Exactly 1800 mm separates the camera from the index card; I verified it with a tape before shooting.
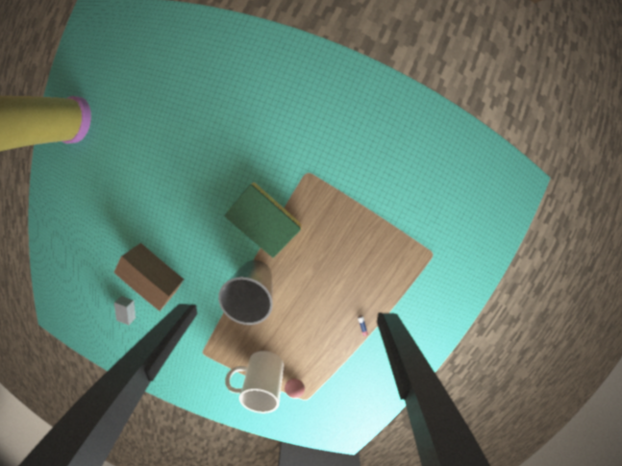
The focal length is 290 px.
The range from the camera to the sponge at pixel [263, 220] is 415 mm.
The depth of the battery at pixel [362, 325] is 489 mm.
